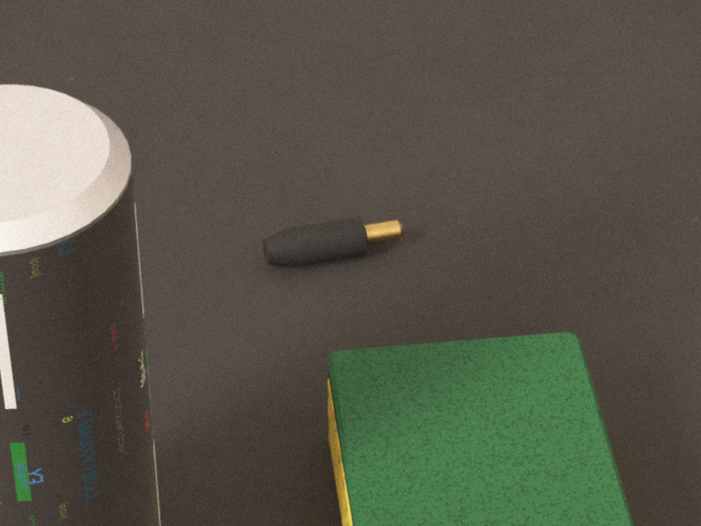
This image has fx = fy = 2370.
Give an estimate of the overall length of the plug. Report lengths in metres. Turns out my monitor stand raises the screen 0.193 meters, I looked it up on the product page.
~0.039 meters
